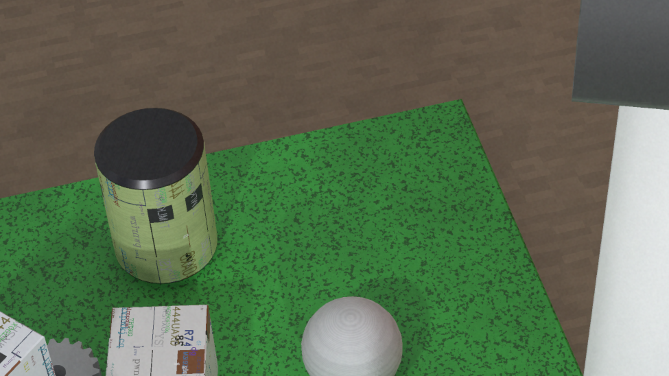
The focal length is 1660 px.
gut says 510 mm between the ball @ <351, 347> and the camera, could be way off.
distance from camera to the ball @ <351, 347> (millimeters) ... 1058
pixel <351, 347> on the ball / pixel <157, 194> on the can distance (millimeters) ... 166
